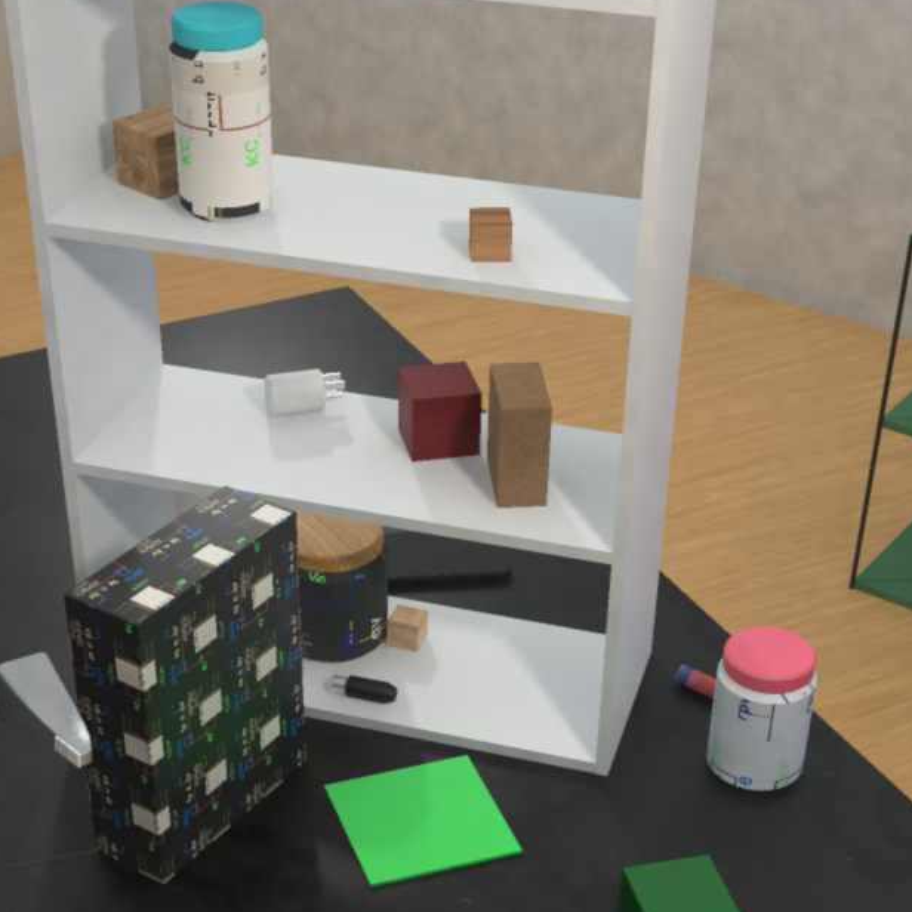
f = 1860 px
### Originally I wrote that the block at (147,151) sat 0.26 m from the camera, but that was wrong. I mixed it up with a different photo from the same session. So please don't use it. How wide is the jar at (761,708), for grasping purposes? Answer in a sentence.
For the jar at (761,708), the width is 0.07 m.

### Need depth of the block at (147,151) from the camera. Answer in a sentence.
The block at (147,151) has a depth from the camera of 1.23 m.

